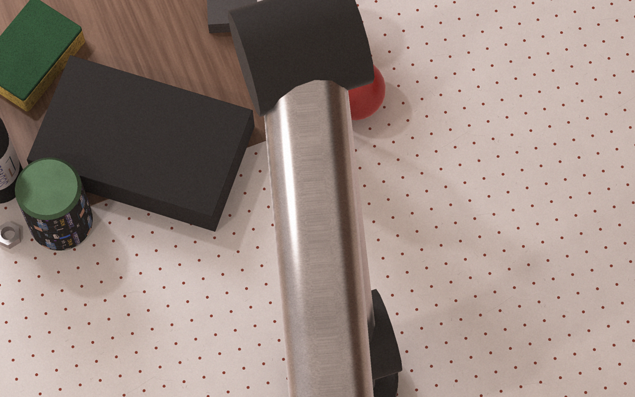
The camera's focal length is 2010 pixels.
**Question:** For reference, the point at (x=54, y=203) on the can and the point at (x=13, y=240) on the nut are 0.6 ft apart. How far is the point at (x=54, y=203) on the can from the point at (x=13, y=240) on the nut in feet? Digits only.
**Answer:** 0.6

